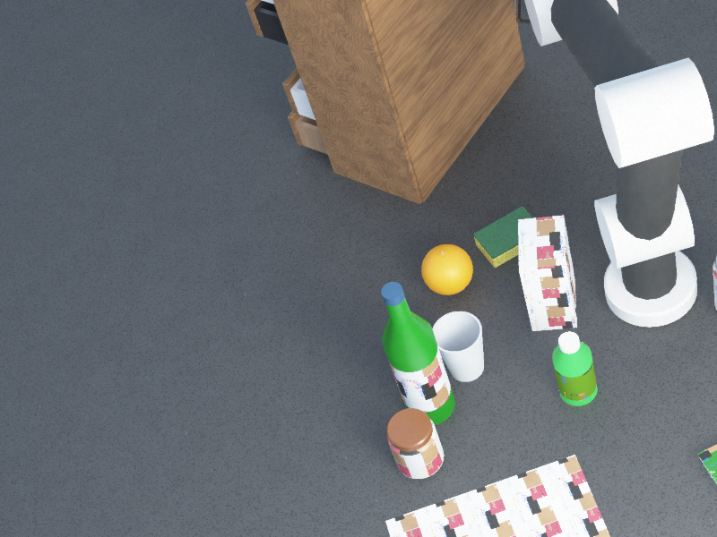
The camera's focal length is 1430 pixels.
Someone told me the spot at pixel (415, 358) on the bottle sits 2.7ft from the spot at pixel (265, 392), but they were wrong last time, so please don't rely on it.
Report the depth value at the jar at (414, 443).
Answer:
6.8ft
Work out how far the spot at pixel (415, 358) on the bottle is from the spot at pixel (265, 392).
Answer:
1.1ft
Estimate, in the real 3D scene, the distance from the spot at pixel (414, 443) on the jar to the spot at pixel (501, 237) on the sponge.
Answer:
1.5ft
